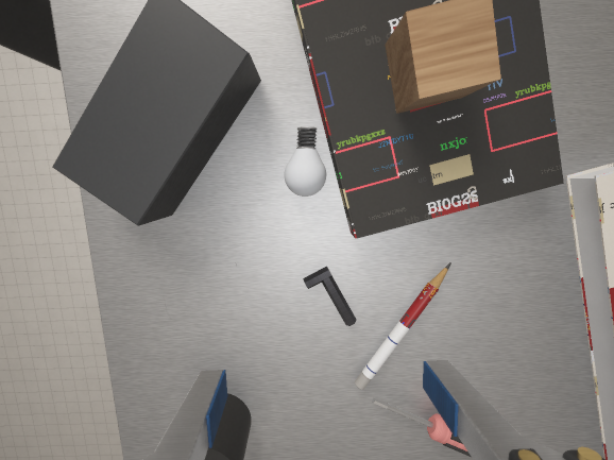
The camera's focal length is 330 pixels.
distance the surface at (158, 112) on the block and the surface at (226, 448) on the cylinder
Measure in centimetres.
Approximately 18.9 cm.
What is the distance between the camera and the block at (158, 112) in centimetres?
Approximately 15.5 cm.
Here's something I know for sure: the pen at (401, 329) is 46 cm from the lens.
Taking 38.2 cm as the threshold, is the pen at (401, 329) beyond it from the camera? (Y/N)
Y.
